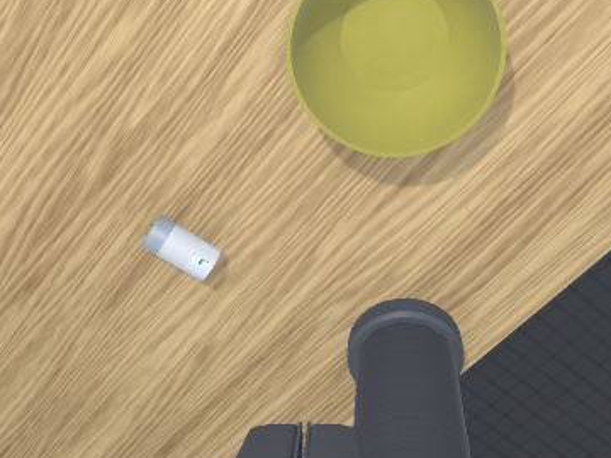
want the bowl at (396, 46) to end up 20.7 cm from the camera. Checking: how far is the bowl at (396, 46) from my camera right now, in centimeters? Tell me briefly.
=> Close to 39.7 cm.
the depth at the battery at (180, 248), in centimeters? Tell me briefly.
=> 46.2 cm from the camera.
